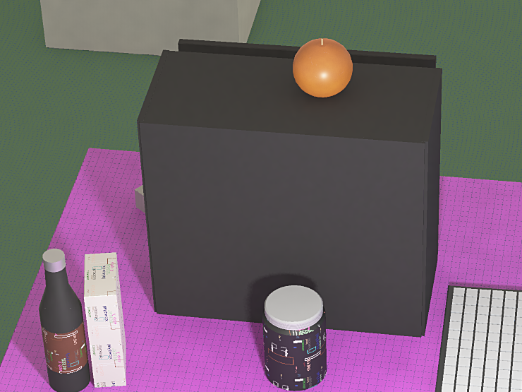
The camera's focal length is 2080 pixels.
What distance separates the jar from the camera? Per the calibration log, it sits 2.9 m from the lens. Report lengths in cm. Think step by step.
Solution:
Depth = 290.0 cm (as stated)
Answer: 290.0 cm
